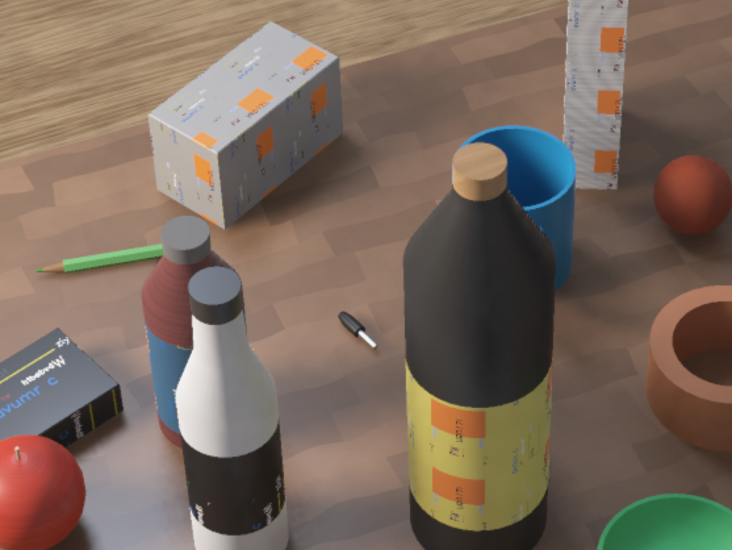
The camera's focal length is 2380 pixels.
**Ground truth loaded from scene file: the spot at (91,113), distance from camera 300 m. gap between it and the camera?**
It looks closer to 303 cm, so I'd double-check that 300 m.

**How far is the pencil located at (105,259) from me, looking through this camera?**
169 cm

